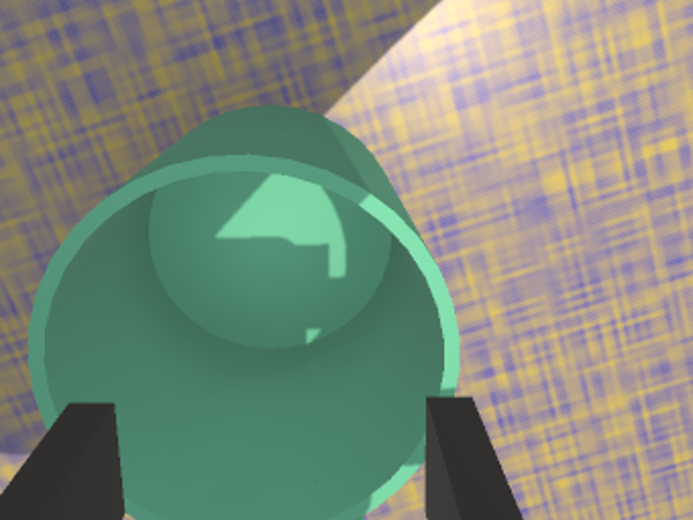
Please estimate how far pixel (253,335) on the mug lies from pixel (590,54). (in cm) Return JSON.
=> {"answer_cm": 13.7}
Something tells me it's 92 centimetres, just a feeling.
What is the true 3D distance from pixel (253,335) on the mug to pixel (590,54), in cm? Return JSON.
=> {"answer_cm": 13.7}
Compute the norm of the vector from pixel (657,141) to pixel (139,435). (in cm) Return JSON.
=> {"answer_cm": 17.2}
